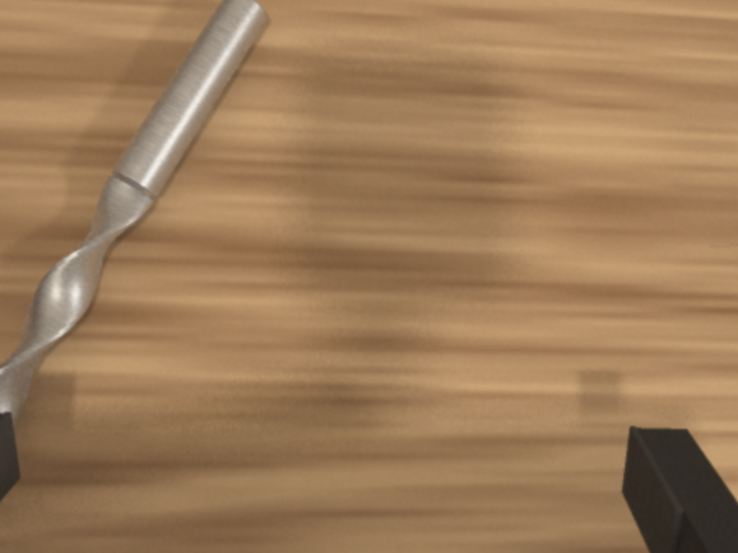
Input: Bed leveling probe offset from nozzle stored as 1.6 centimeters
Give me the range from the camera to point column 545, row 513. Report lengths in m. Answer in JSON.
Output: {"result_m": 0.124}
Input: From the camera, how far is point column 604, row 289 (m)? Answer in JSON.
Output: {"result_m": 0.132}
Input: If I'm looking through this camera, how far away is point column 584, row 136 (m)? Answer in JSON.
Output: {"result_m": 0.136}
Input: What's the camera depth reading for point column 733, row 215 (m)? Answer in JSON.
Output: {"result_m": 0.136}
